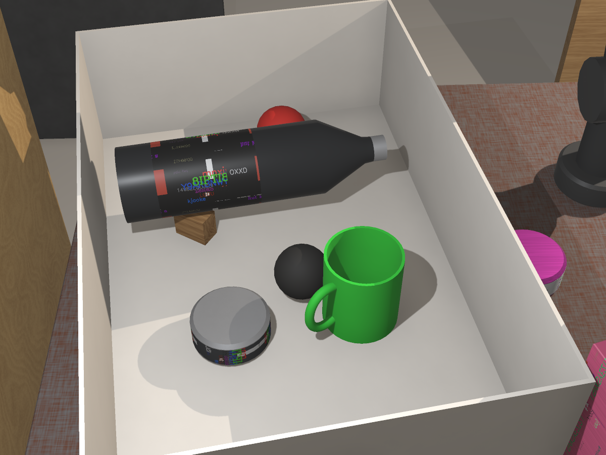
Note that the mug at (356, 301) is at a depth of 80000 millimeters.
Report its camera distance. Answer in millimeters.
That 80000 millimeters doesn't fit this picture. I'd estimate 823 millimeters.

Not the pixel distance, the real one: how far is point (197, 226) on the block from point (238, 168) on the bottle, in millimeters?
98 millimeters

